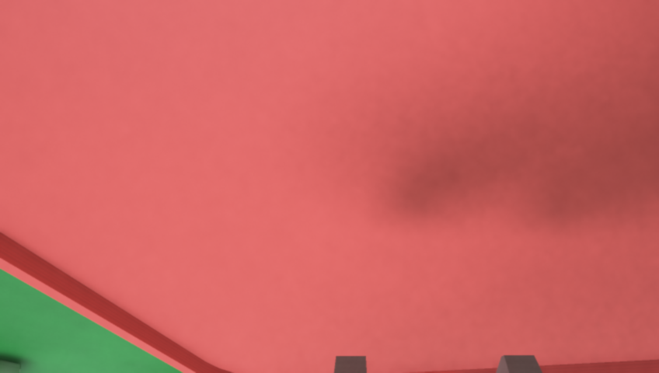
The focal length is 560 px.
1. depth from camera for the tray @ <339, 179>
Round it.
15 cm
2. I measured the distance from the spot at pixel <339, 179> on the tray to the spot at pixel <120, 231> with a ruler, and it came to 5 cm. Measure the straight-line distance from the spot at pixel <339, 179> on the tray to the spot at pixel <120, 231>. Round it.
5 cm
